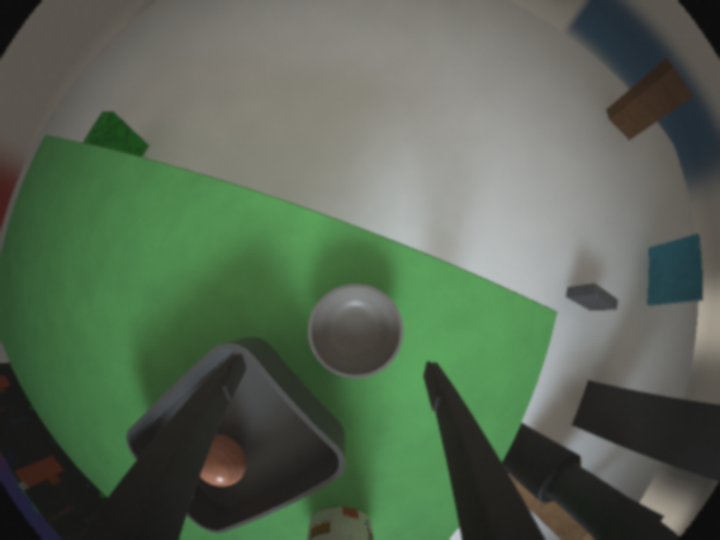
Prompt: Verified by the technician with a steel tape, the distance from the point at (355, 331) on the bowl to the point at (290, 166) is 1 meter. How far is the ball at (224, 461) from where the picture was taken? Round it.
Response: It's 0.16 meters away.

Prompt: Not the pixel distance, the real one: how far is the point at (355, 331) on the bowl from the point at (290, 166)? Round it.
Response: It's 1 meter, as stated.

